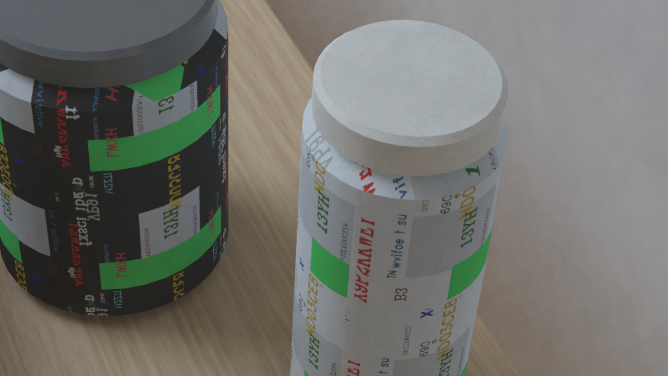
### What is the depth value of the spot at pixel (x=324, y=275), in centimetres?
Around 43.2 centimetres

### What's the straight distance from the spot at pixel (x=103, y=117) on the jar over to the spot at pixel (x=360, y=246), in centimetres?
Around 9.9 centimetres

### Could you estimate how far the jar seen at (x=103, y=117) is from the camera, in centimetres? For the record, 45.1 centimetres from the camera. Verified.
45.1 centimetres

